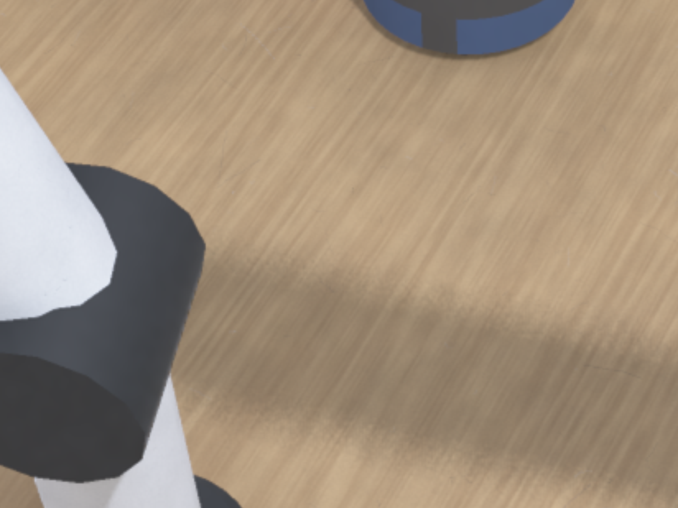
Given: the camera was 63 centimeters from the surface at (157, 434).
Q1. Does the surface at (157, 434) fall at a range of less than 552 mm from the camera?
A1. no

